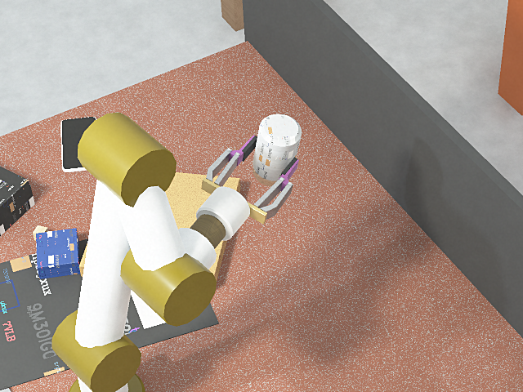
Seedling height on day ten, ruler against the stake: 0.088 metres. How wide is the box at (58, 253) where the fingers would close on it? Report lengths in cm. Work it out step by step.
Distance from the camera ≈ 231.5 cm
Edges: (37, 256), (78, 250)
Span in pixels = √((78 - 37)² + (256 - 250)²) = 41 px
Focal length ≈ 1330 px
Actual span = distance from the camera × span in pixels / focal length = 231.5 × 41 / 1330 = 7.1 cm
